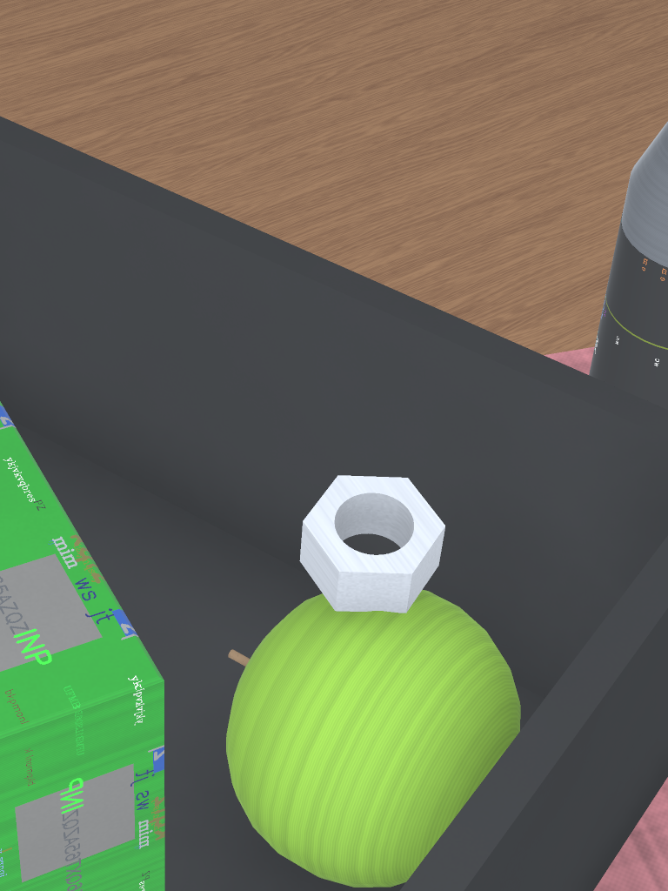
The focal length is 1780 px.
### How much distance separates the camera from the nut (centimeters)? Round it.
About 47 cm

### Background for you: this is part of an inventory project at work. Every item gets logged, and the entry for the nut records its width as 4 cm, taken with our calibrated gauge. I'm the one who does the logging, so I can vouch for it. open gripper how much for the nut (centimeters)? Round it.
4 cm

